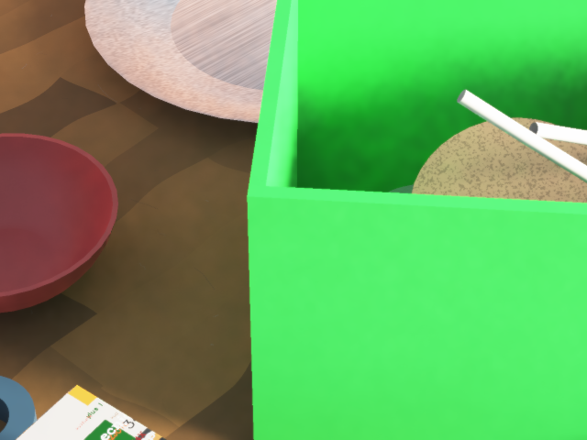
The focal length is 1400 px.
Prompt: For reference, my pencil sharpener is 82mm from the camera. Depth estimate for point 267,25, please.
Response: 968mm or so.

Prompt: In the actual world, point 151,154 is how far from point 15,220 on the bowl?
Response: Around 99mm, point to point.

